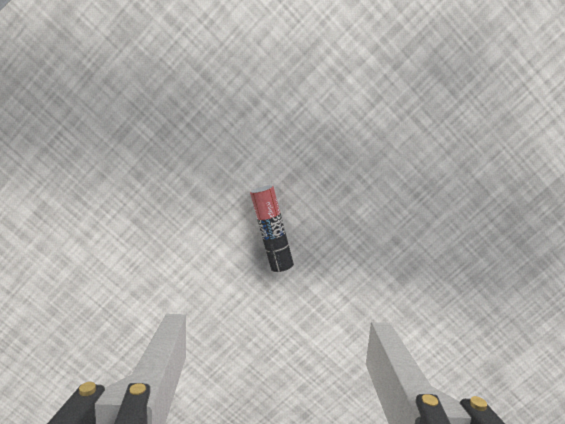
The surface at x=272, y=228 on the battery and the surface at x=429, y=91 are 11.8cm apart.
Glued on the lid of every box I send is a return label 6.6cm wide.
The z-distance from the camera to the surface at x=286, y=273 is 25.4cm.
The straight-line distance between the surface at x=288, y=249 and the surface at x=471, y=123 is 12.8cm.
